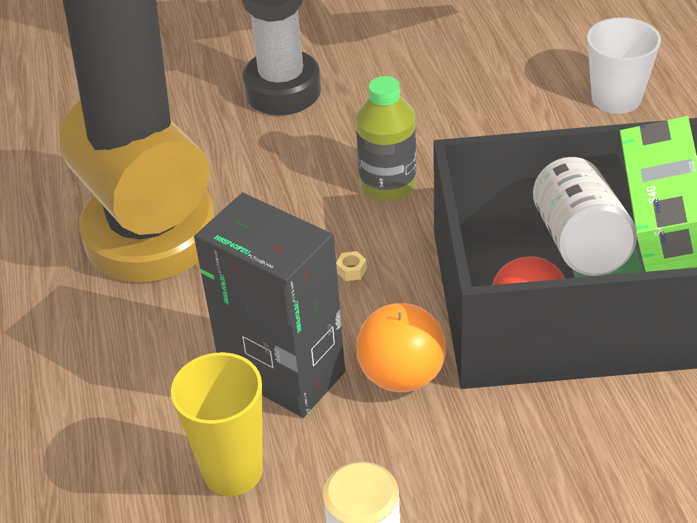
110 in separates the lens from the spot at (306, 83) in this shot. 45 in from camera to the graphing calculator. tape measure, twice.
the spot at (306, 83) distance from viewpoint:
110 in.
